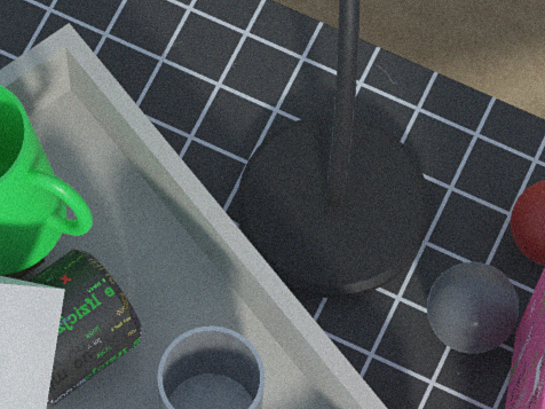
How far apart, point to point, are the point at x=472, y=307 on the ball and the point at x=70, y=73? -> about 33 centimetres
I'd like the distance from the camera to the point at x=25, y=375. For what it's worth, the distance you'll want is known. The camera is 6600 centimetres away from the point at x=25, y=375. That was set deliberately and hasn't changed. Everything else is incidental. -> It looks closer to 135 centimetres, so I'd double-check that 6600 centimetres.
